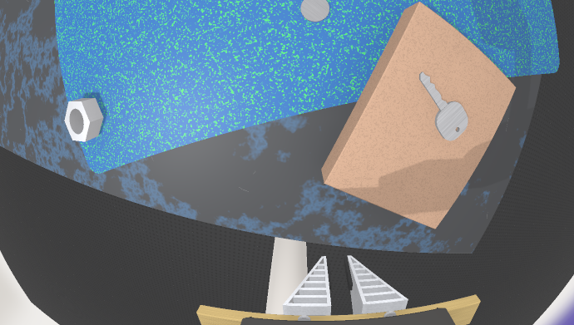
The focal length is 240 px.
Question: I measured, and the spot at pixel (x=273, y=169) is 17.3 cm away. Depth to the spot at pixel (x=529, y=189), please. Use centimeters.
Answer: 86.9

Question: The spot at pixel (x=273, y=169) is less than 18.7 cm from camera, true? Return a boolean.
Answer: true

